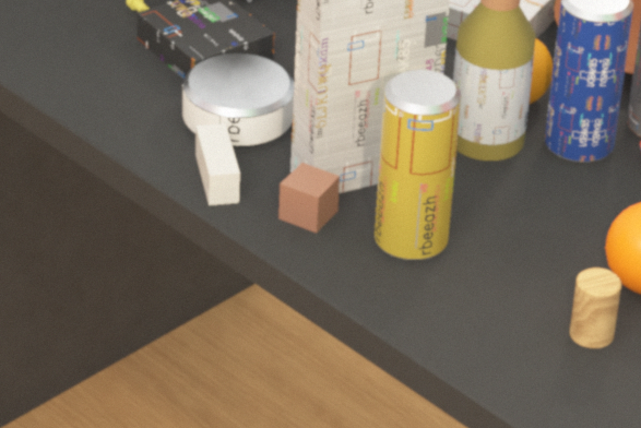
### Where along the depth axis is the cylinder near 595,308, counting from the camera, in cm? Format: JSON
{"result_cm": 164}

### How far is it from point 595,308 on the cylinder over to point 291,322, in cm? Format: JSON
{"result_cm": 139}

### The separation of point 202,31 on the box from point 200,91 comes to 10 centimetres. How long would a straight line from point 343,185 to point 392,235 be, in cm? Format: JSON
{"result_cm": 9}

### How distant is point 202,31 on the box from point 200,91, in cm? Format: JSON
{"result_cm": 10}

